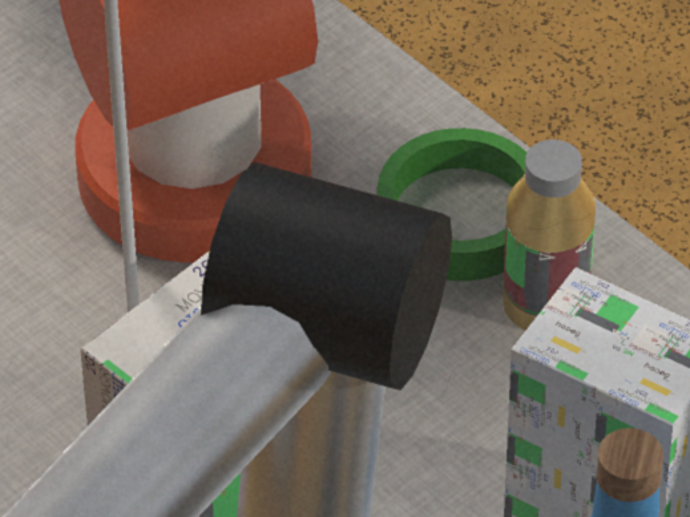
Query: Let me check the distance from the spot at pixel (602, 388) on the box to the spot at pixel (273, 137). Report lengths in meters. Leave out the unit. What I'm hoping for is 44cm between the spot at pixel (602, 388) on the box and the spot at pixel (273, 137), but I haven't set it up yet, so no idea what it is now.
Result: 0.36
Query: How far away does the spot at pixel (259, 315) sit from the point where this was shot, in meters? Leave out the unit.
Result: 1.57
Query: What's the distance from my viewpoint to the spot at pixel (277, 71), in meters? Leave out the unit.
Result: 2.06
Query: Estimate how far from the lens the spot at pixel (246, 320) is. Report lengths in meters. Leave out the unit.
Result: 1.57
